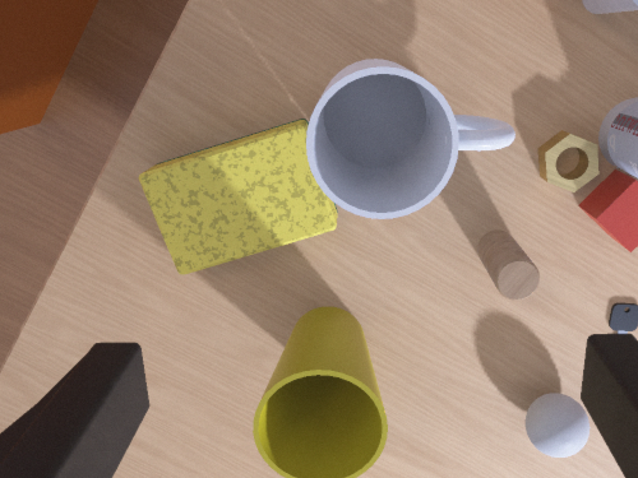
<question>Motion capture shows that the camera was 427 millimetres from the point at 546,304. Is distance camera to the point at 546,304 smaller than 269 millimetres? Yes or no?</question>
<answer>no</answer>
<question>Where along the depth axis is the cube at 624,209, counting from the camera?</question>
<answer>roughly 371 millimetres</answer>
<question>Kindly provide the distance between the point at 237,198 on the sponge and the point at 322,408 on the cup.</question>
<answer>roughly 144 millimetres</answer>
